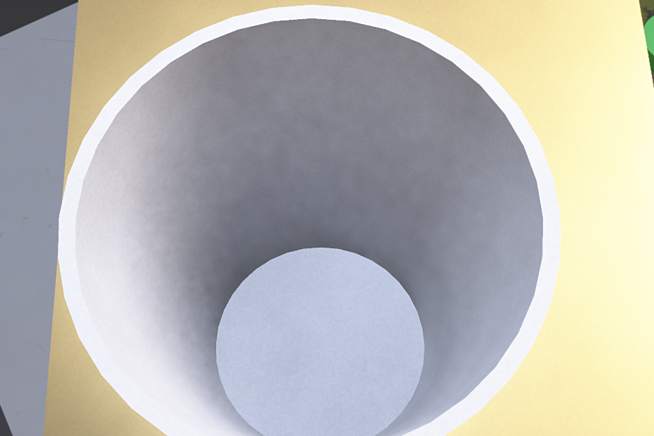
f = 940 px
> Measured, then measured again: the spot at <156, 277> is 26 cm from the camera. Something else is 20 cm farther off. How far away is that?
46 cm
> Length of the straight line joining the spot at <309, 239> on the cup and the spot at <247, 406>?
6 cm
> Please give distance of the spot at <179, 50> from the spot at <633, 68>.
20.3 cm
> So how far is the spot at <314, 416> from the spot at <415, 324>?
4.6 cm
